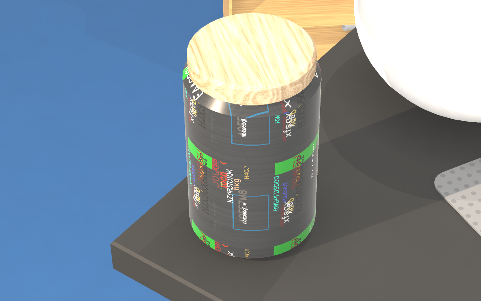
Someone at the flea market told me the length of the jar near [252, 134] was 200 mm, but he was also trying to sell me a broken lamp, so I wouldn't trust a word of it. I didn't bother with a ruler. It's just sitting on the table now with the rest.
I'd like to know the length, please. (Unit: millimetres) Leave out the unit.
163
